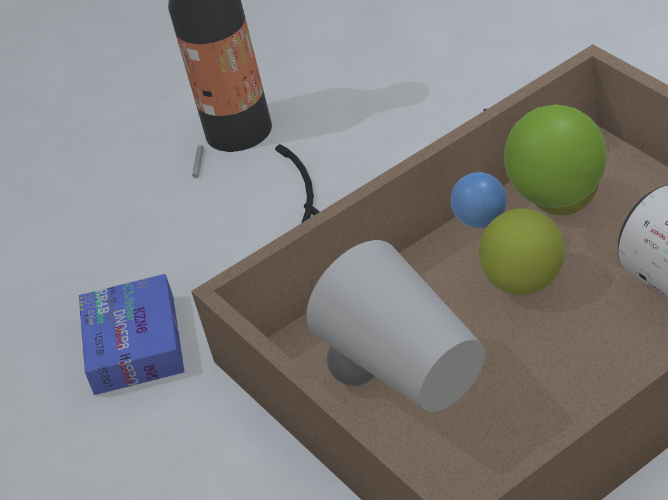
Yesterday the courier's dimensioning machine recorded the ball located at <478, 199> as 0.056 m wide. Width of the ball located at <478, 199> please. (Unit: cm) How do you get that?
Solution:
Physical size = 5.6 cm (your figure)
No estimate is needed, so the answer is 5.6 cm.
